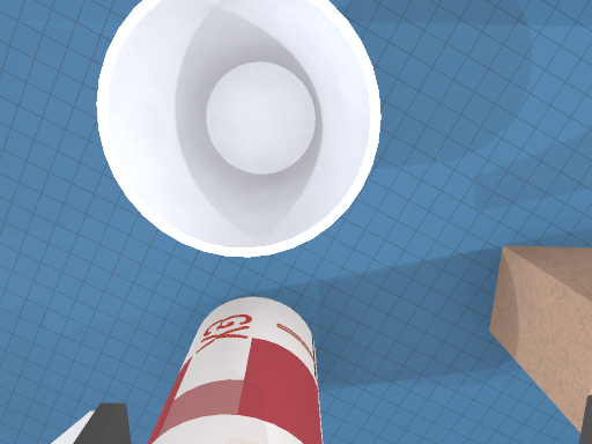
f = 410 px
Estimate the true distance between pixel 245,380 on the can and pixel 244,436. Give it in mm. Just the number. 26
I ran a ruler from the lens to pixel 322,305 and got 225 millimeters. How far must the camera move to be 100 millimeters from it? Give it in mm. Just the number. 125
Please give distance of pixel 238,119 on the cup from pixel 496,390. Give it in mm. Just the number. 208
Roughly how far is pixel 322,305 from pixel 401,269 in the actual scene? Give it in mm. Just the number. 47
